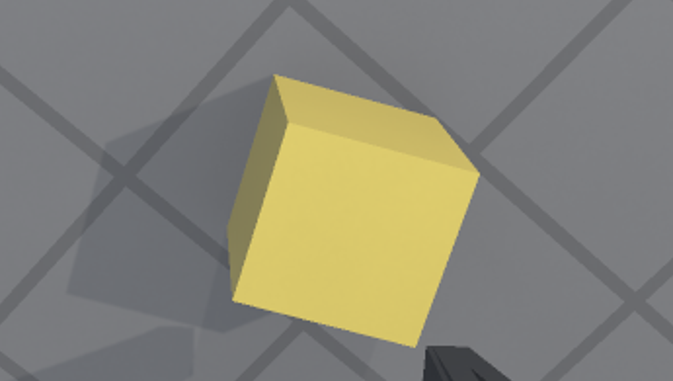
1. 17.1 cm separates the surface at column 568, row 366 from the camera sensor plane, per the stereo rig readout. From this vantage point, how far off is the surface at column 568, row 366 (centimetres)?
17.1 centimeters
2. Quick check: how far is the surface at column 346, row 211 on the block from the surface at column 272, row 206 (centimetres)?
0.9 centimeters
